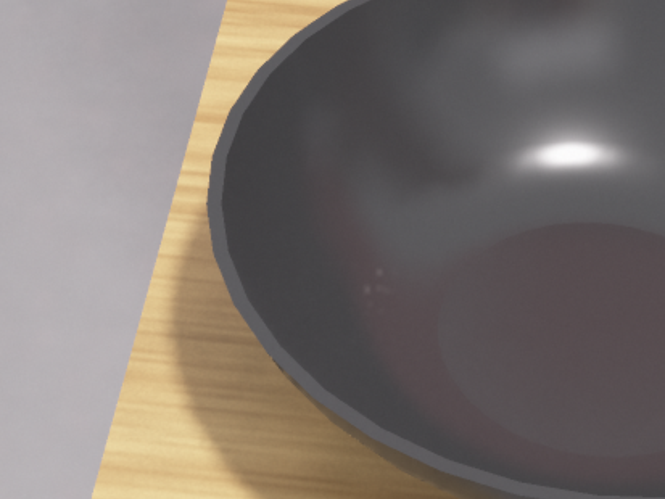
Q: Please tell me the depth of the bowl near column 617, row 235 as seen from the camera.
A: 52.8cm
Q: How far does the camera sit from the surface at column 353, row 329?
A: 49.8cm
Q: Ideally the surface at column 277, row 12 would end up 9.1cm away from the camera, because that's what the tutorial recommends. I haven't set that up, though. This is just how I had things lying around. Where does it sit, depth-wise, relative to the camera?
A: 59cm
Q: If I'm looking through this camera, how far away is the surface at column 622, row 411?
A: 49cm
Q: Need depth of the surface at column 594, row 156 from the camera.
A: 53.9cm
